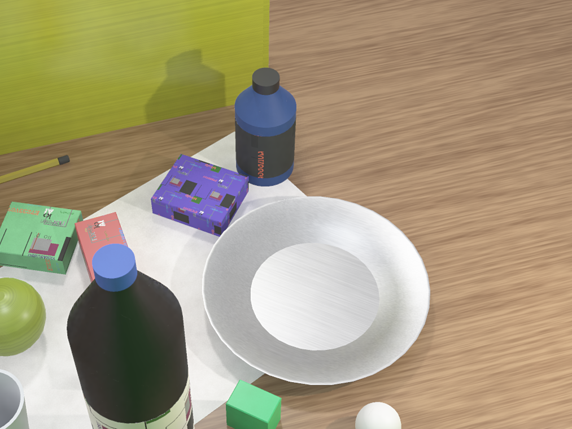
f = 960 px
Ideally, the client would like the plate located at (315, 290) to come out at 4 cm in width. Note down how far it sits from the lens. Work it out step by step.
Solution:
True size ≈ 23.7 cm
Opposite edges: (202, 290), (429, 290)
Size in pixels = 429 - 202 = 227 px
Distance from the camera = focal length × true size / size in pixels = 960 × 23.7 / 227 = 100.2 cm
